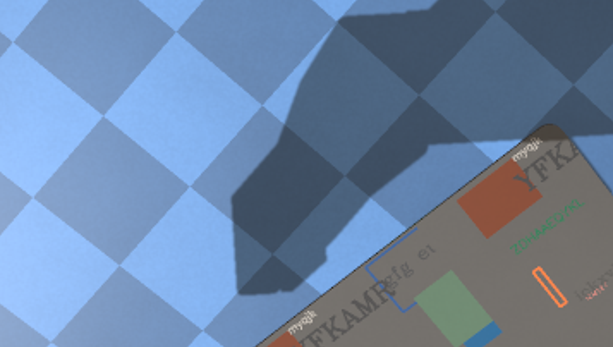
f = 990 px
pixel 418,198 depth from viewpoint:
19.9 cm
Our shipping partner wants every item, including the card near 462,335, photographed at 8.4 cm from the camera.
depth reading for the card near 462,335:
20.7 cm
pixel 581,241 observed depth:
20.3 cm
